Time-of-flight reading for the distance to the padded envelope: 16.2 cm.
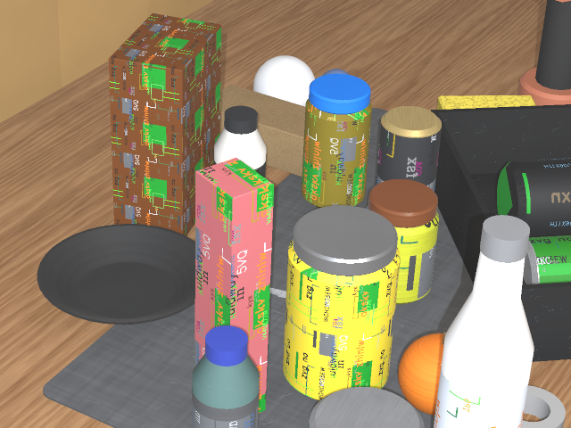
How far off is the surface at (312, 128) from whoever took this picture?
127.6 cm.
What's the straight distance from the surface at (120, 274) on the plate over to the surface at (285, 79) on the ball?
32.6 cm.
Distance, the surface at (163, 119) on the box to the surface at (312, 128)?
15.1 cm.
